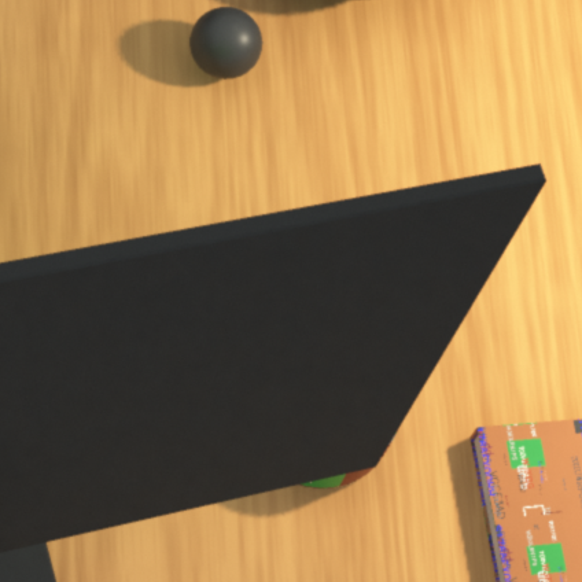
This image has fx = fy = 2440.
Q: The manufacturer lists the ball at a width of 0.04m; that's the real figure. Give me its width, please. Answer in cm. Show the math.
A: Real size ≈ 4.0 cm (given)
Answer: 4.0 cm
